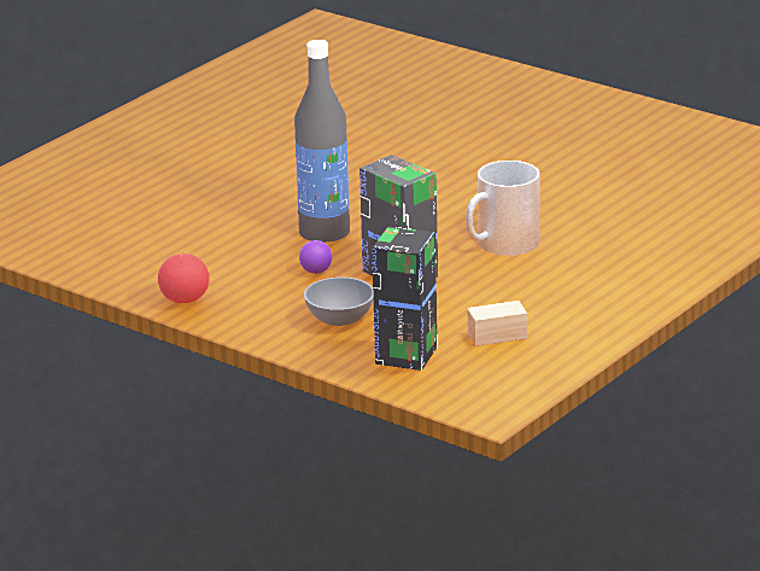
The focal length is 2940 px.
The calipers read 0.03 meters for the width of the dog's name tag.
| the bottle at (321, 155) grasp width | 0.07 meters |
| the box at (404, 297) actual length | 0.19 meters |
